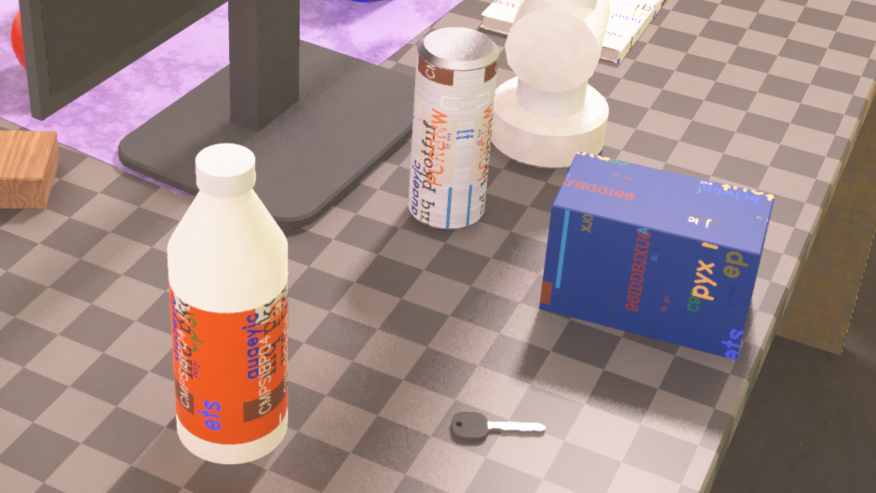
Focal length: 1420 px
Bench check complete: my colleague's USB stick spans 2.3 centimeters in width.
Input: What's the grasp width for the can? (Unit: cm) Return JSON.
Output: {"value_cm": 5.1}
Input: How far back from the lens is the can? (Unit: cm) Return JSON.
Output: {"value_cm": 92.6}
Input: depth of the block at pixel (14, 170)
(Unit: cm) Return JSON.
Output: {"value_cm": 98.3}
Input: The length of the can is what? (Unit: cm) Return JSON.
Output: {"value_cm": 13.9}
